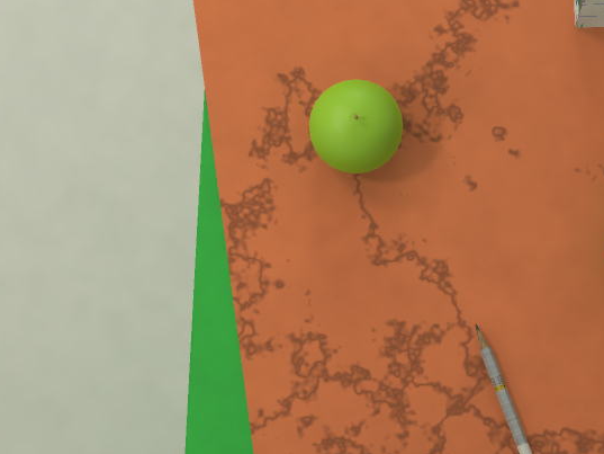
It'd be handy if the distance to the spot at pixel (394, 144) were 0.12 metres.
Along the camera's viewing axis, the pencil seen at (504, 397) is 2.68 metres out.
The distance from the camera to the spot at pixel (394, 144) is 2.67 metres.
